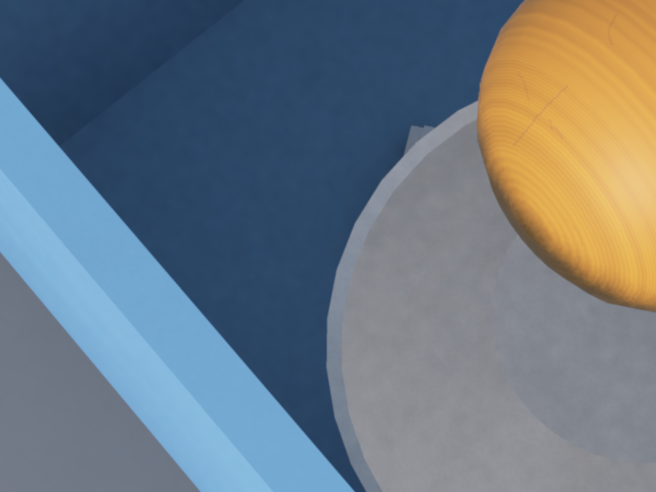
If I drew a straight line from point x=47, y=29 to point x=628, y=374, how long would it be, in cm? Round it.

15 centimetres

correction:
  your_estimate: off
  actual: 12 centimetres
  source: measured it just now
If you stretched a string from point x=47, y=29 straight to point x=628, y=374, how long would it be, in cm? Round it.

12 centimetres

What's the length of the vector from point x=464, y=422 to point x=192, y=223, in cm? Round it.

10 centimetres

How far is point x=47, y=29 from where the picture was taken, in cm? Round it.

37 centimetres

